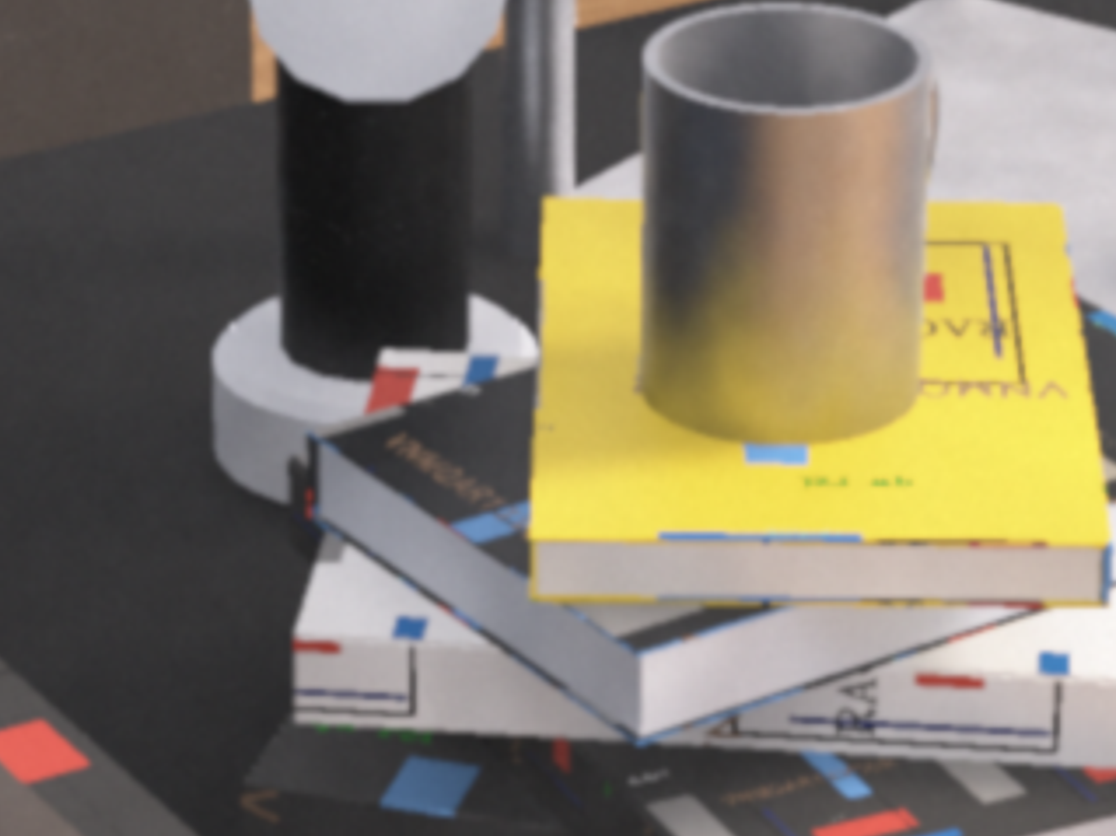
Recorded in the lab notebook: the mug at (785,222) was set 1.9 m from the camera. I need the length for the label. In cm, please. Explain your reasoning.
Distance = 190.0 cm (from the question)
Endpoints: (780, 446), (794, 5)
Size in pixels = sqrt((794 - 780)**2 + (446 - 5)**2) = 441 px
Focal length ~ 5960 px
Physical size = distance * size in pixels / focal length = 190.0 * 441 / 5960 = 14.1 cm
